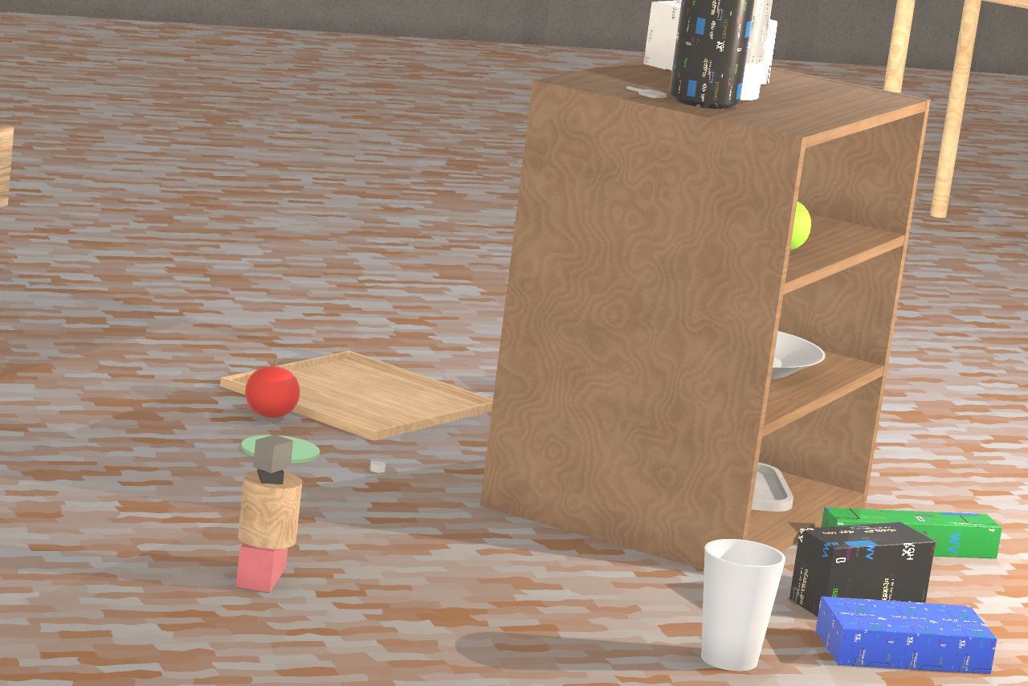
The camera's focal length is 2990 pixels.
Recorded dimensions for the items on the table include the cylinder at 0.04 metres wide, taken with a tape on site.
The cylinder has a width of 0.04 metres.
